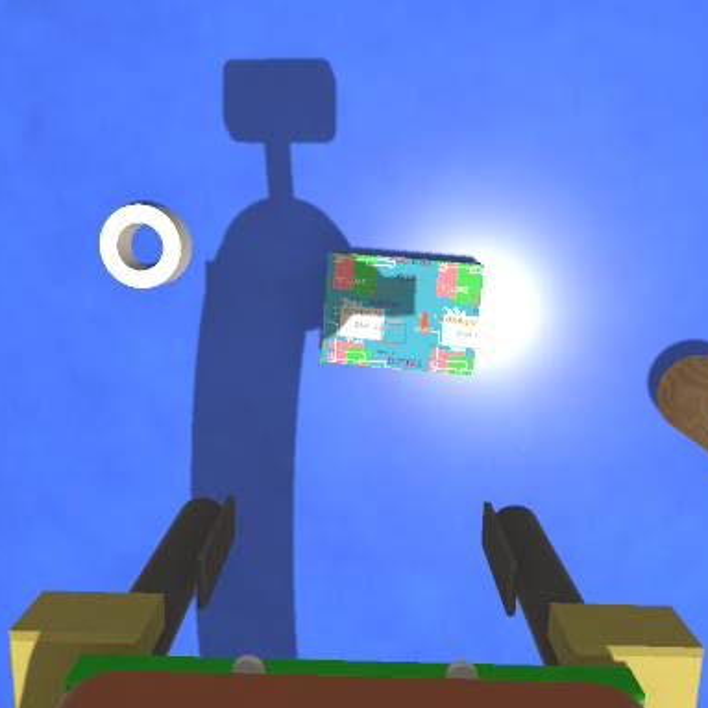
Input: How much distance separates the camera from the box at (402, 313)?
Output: around 0.33 m
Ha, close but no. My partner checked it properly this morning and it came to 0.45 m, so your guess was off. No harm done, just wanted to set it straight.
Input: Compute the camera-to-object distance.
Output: 0.45 m
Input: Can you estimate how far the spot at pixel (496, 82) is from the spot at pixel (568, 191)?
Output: around 0.11 m
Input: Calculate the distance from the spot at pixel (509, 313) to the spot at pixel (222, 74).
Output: around 0.34 m
